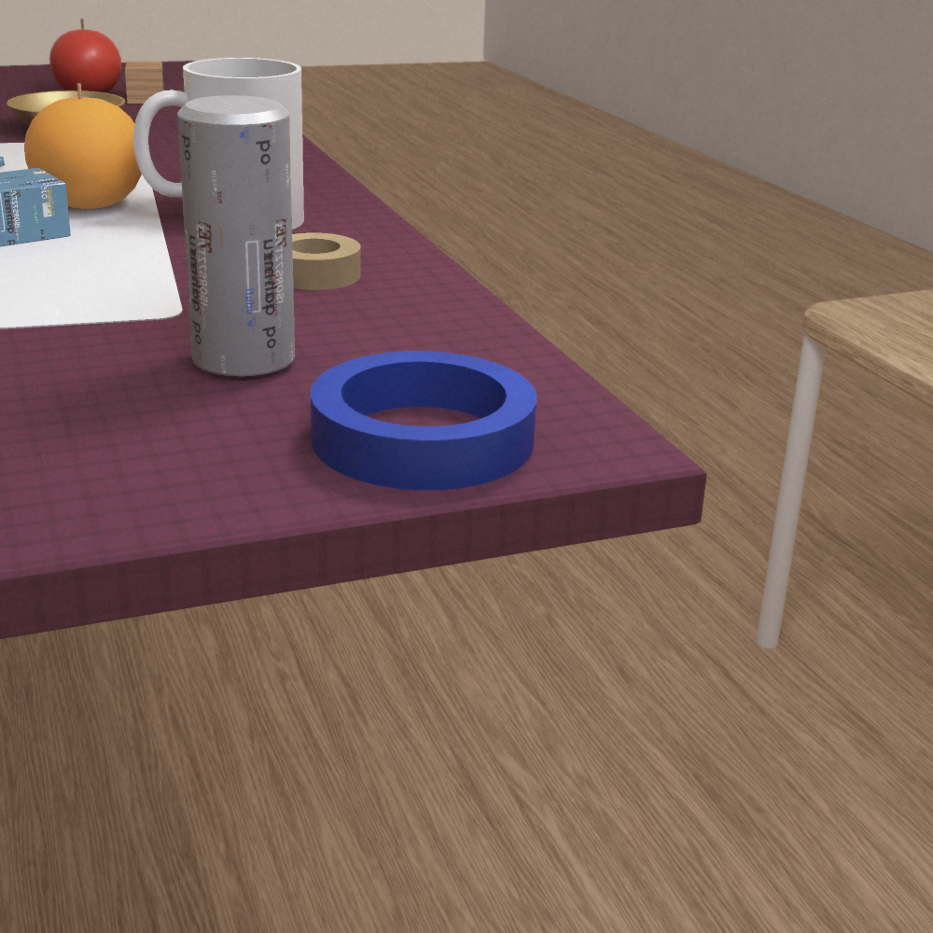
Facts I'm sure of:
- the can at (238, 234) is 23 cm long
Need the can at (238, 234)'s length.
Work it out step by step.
True span ≈ 23.0 cm, as given
No estimate is needed, so the answer is 23.0 cm.
